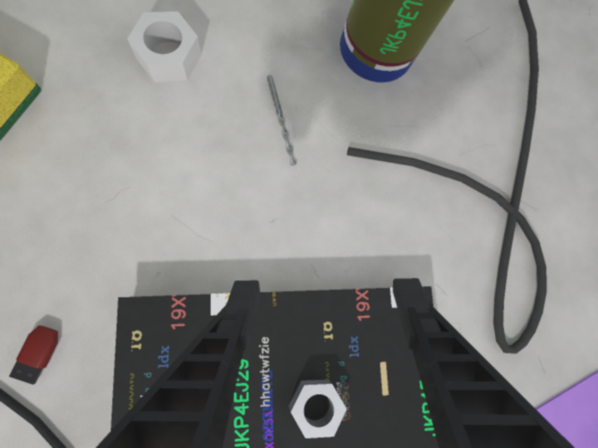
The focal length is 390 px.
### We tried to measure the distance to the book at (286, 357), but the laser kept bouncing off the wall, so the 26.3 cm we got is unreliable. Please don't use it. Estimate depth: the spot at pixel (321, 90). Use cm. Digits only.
28.2

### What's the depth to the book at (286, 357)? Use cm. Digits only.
22.1

